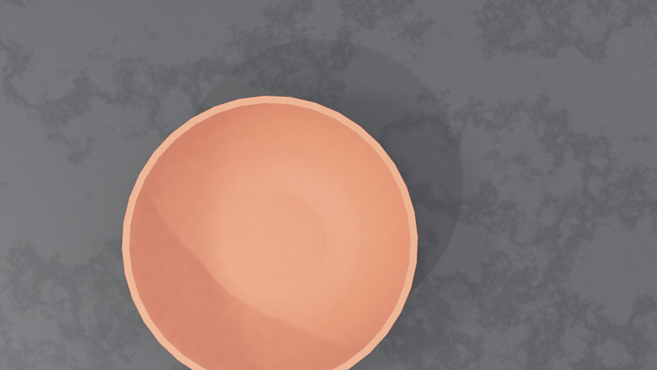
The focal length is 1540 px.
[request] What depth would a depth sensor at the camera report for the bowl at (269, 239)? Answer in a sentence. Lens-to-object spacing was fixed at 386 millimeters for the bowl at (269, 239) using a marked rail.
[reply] No need to estimate: it's 386 millimeters.
